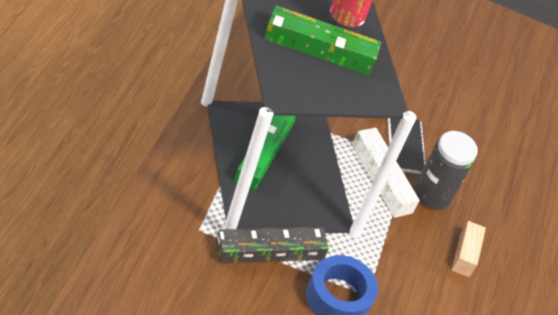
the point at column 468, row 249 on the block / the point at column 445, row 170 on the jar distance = 0.5 feet.
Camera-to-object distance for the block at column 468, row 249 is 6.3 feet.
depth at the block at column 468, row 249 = 6.3 feet.
